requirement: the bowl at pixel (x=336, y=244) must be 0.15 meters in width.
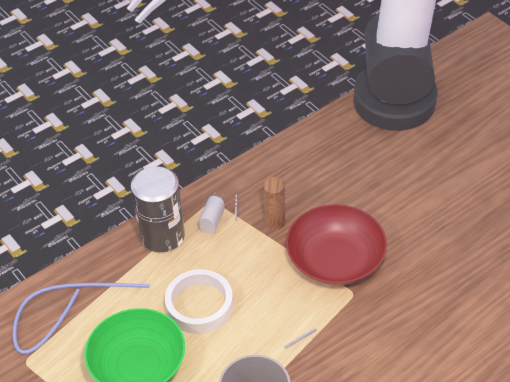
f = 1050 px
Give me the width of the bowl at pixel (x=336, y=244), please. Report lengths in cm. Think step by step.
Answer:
Distance from the camera ≈ 150.4 cm
Endpoints: (286, 244), (386, 244)
Span in the image = 386 - 286 = 100 px
Real span = distance from the camera × span in the image / focal length = 150.4 × 100 / 1050 = 14.3 cm
